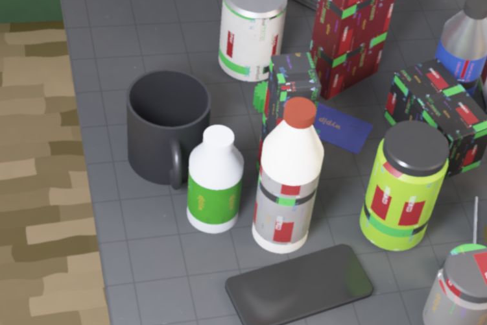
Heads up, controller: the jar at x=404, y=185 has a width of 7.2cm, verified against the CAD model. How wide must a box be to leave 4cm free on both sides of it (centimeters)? It works out to 15.2cm.
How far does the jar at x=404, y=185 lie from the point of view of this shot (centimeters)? 104.2cm from the camera.
